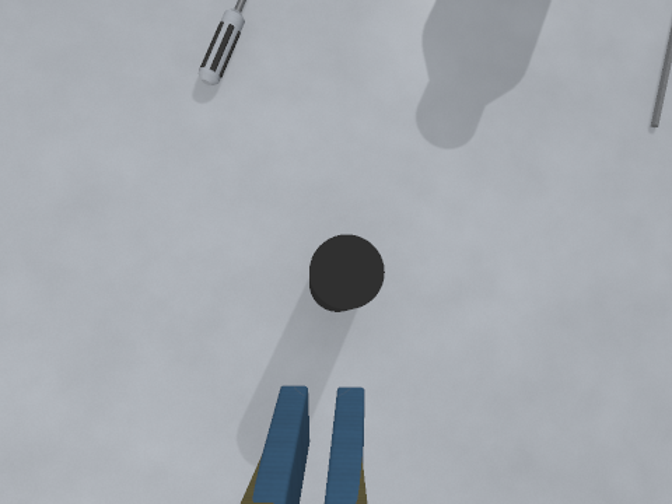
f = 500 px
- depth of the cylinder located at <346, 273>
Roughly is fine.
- The cylinder located at <346, 273> sits about 8 inches away.
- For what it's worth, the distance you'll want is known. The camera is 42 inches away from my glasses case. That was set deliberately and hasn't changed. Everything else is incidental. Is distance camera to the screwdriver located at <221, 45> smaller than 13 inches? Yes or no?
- Yes
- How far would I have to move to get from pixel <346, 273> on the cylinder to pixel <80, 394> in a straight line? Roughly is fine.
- ~6 inches
